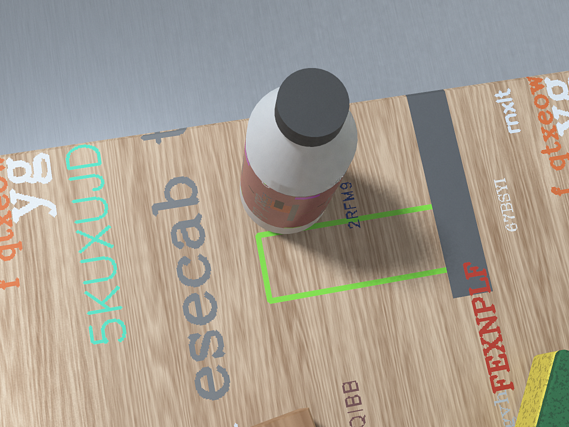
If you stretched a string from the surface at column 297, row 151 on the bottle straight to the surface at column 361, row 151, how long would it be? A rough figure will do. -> 5 inches
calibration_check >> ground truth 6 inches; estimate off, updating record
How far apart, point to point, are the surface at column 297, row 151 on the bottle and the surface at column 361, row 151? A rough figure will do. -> 6 inches
